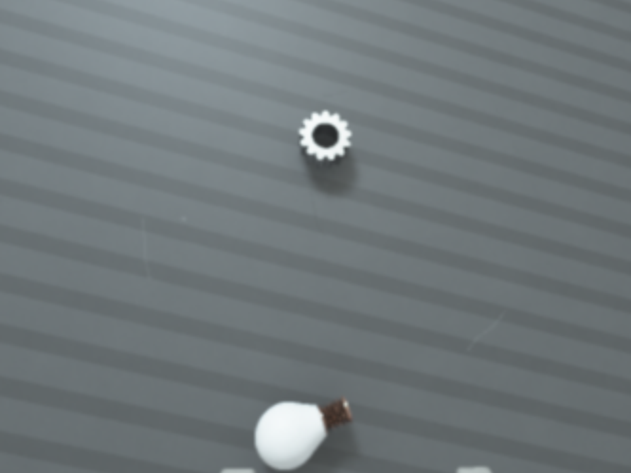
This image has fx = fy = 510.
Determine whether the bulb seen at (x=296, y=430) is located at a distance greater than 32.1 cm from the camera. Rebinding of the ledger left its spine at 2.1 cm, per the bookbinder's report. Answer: No.
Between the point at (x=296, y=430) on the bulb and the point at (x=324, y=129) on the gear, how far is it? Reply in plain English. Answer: Around 15.8 cm, point to point.
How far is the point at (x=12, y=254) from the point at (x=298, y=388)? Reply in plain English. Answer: About 15.8 cm.
